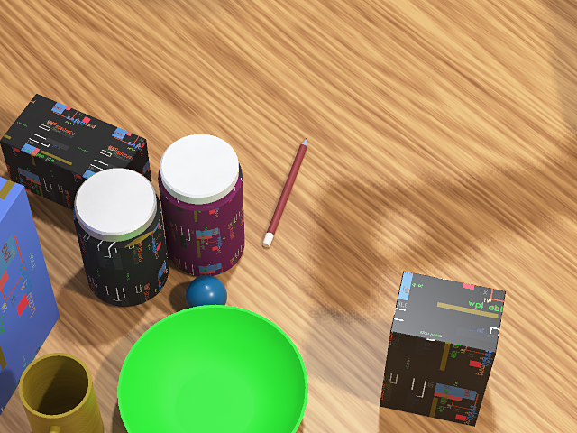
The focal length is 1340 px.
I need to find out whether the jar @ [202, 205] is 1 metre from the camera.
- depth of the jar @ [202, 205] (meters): 1.3
